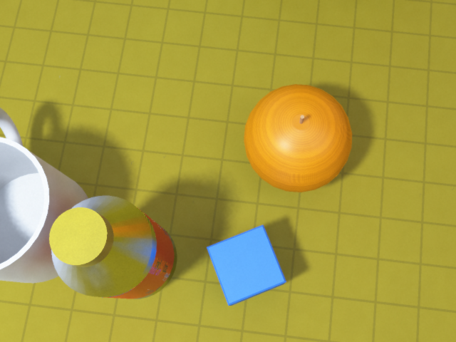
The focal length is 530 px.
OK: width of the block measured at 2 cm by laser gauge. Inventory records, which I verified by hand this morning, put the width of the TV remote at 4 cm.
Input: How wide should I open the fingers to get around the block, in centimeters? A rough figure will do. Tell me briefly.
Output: 2 cm wide.
